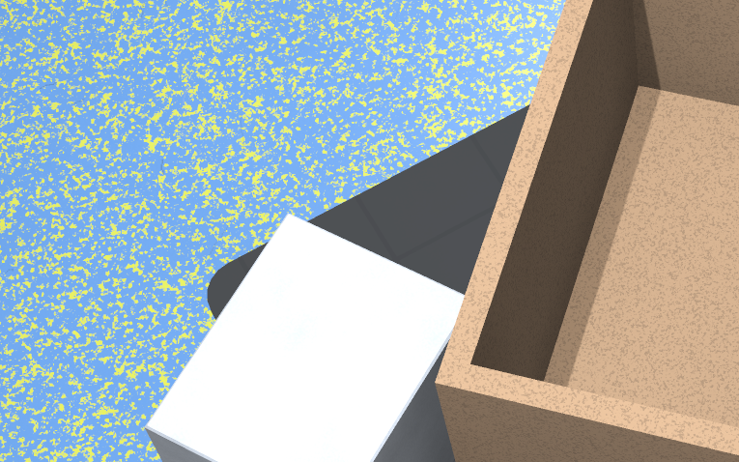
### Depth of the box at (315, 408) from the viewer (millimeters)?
806 millimeters

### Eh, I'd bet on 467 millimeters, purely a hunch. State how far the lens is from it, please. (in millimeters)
806 millimeters

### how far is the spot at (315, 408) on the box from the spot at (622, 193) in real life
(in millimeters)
173 millimeters

